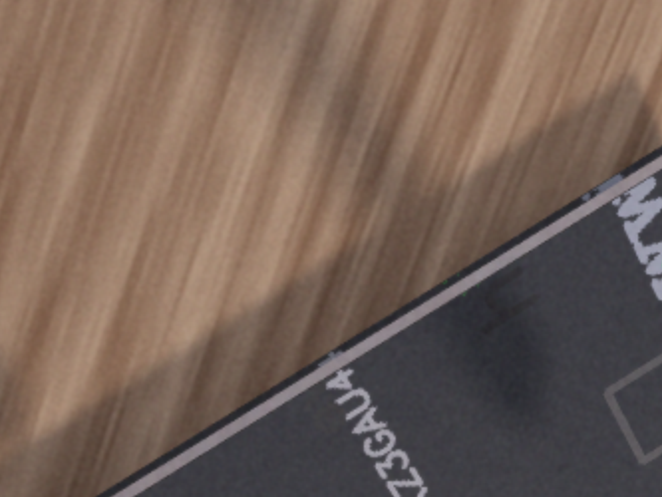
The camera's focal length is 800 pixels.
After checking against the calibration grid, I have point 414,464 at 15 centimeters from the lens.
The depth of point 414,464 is 15 centimeters.
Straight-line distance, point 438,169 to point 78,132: 6.7 centimeters.
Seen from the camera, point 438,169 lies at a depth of 15.8 centimeters.
